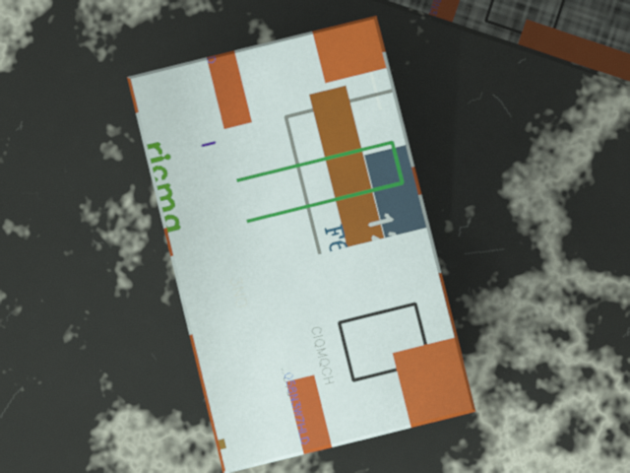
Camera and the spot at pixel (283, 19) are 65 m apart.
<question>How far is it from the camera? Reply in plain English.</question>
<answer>Roughly 64.7 cm. The 65 m figure must have the wrong number or unit.</answer>
